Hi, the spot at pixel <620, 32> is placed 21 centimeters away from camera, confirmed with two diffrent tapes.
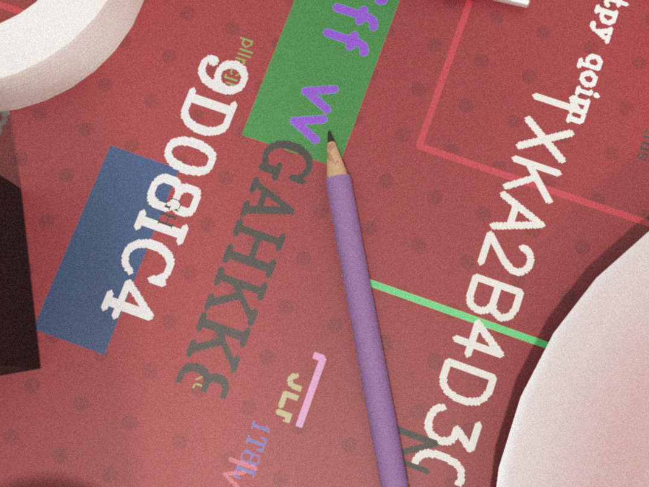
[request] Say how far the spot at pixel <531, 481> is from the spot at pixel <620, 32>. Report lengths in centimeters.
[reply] 11.6
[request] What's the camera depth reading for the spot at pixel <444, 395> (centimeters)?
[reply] 19.4
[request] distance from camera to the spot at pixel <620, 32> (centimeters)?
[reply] 21
